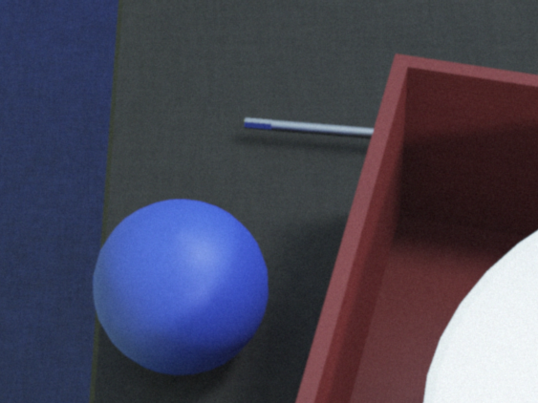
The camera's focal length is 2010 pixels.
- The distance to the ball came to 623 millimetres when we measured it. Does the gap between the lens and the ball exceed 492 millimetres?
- yes
